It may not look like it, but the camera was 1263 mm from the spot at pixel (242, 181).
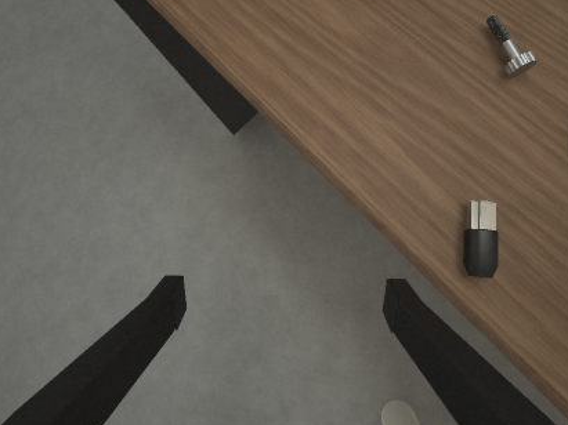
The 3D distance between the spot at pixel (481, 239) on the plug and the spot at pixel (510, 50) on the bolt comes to 125 mm.
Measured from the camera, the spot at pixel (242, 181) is 1263 mm away.
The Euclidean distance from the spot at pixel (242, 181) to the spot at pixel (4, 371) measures 1185 mm.
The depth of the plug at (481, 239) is 187 mm.
